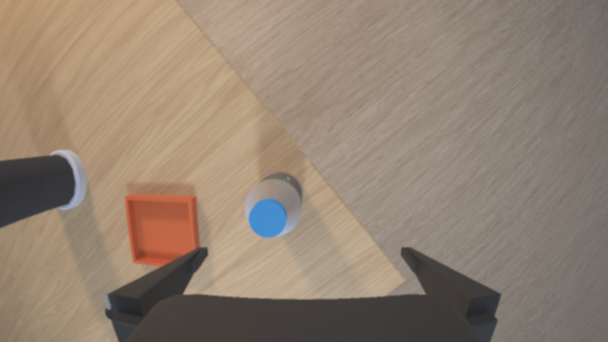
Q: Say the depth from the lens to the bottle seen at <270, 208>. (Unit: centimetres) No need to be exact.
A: Depth: 23 cm.
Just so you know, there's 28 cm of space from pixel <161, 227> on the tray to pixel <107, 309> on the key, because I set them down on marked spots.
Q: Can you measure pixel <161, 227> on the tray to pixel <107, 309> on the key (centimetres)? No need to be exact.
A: 28 cm
